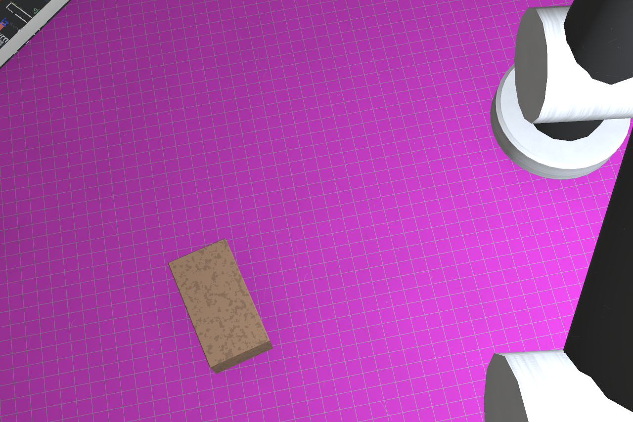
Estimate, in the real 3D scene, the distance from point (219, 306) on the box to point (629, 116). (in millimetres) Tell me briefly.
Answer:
roughly 397 mm
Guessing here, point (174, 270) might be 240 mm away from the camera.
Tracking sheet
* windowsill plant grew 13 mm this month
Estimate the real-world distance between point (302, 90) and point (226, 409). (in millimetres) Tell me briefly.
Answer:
Around 330 mm.
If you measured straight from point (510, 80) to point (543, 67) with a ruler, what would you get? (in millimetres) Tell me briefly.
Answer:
Around 125 mm, point to point.
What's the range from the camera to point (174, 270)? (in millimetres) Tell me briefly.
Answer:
Roughly 676 mm from the viewpoint.
